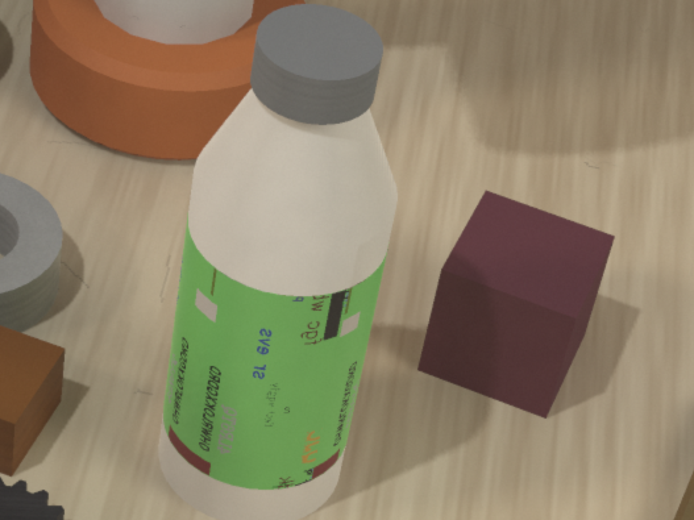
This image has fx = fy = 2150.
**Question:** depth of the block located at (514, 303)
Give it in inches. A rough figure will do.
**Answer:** 24 inches

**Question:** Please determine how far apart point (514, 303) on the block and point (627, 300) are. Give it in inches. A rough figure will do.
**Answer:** 3 inches

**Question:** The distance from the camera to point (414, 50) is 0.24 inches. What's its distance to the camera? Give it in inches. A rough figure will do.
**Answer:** That 0.24 inches doesn't fit this picture. I'd estimate 30 inches.

